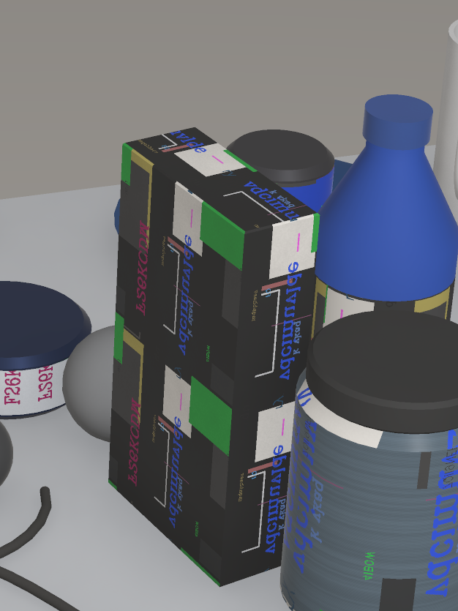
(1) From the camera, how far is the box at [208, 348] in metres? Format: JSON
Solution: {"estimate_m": 1.02}
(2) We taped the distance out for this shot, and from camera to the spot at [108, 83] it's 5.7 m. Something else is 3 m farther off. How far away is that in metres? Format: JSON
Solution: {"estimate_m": 8.7}
